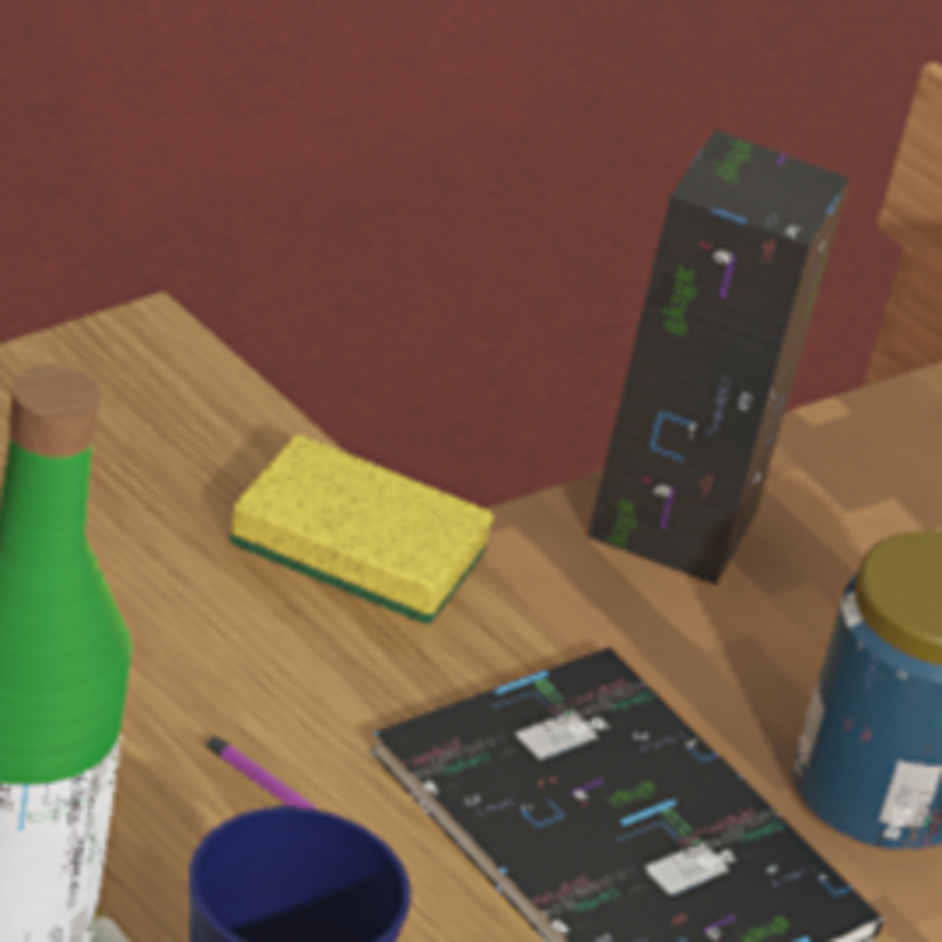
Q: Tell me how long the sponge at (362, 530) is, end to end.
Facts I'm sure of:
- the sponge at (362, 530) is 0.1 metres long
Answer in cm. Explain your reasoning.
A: Physical size ~ 10.0 cm (your figure)
Answer: 10.0 cm
